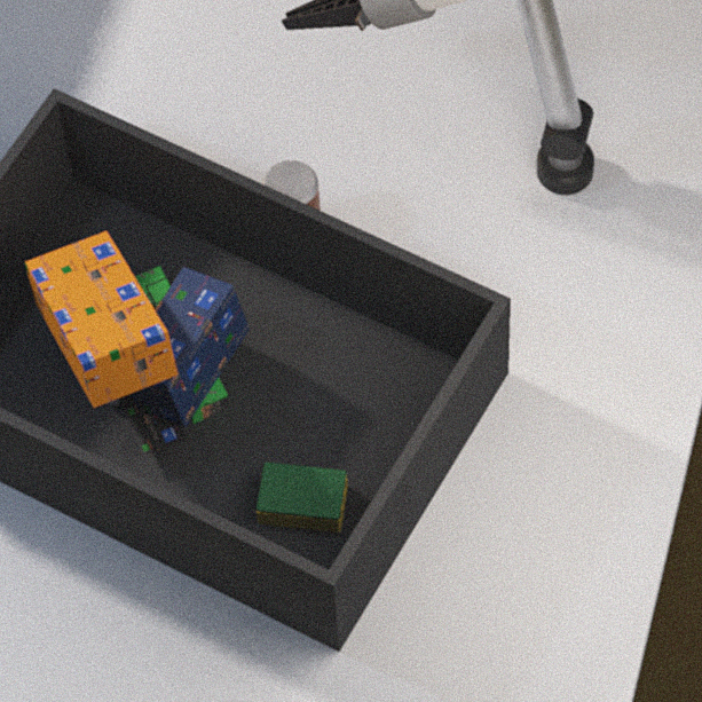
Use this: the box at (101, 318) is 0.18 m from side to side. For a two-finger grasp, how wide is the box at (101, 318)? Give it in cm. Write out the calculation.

True size ≈ 18.0 cm (given)
Answer: 18.0 cm
